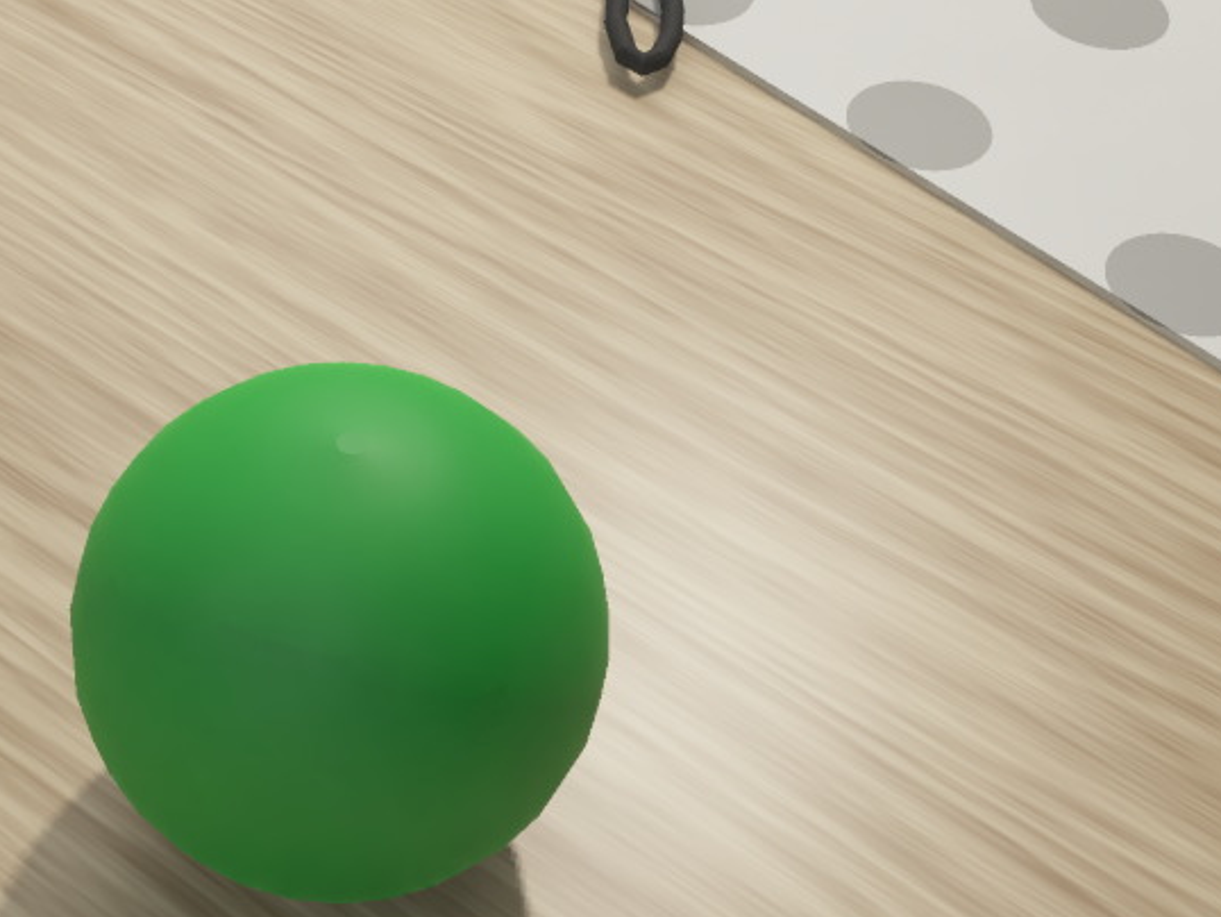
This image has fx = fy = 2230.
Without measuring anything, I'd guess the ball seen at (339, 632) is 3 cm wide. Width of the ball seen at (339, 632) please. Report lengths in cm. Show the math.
Distance ≈ 22.4 cm
Opposite edges: (107, 764), (570, 500)
Apparent size = √((570 − 107)² + (764 − 500)²) = 533 px
True size = distance × apparent size / focal length = 22.4 × 533 / 2230 = 5.4 cm
